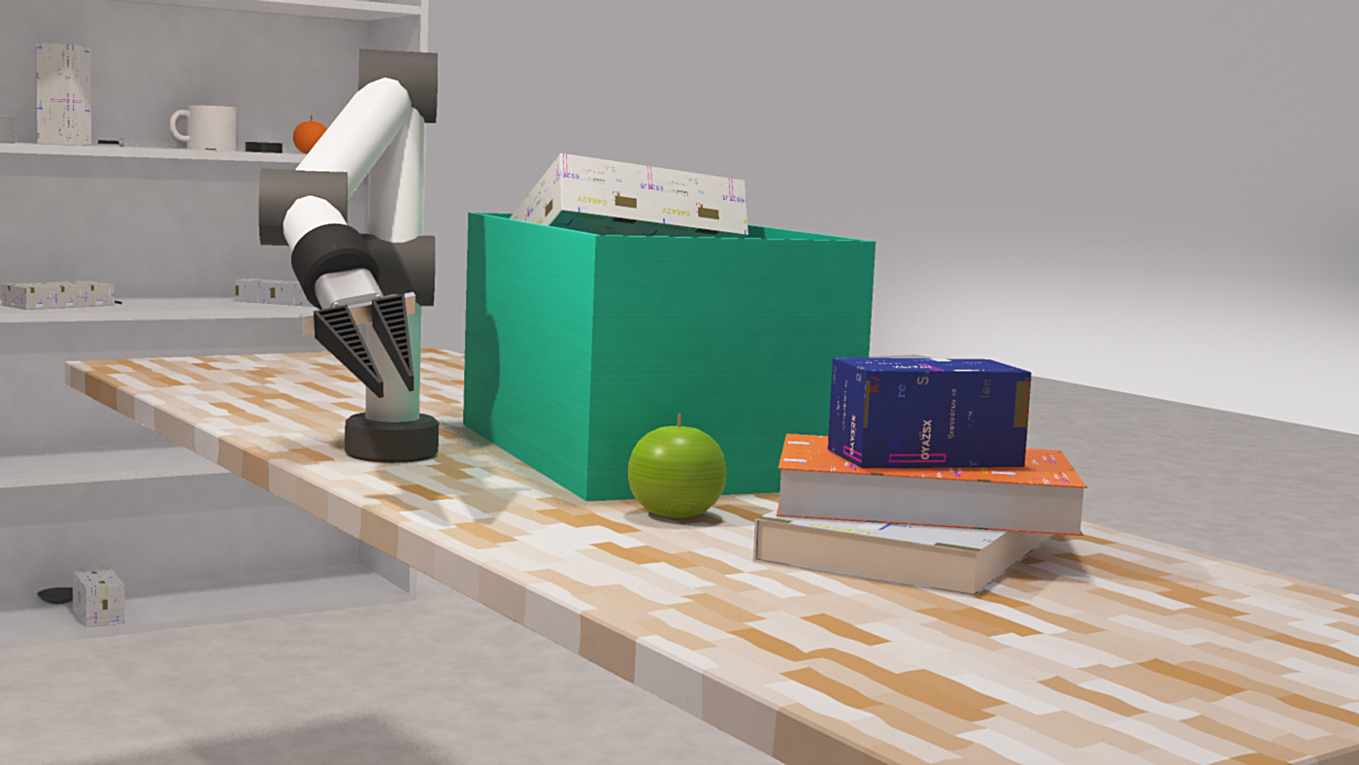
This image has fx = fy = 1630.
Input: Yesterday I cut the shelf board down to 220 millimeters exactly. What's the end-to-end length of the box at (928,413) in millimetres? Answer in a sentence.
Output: It's about 147 millimeters long.
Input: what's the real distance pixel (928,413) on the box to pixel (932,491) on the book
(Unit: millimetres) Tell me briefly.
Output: Estimated: 62 millimeters.
